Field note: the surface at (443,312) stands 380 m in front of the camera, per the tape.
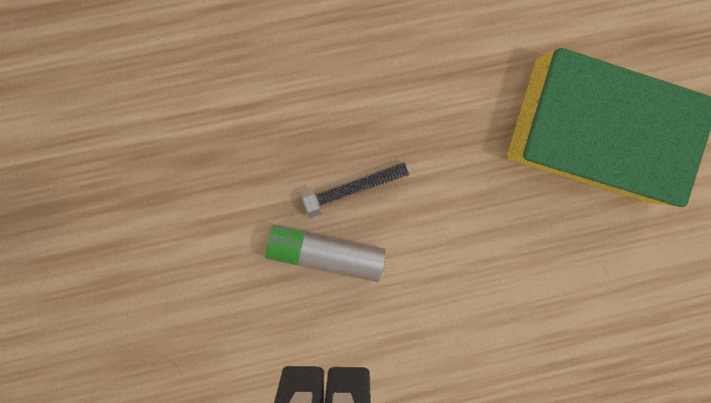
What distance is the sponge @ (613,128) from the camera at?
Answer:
Approx. 345 mm
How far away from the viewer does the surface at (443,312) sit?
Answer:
Roughly 384 mm. The 380 m figure must have the wrong number or unit.
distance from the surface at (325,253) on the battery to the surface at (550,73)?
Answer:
Approx. 166 mm
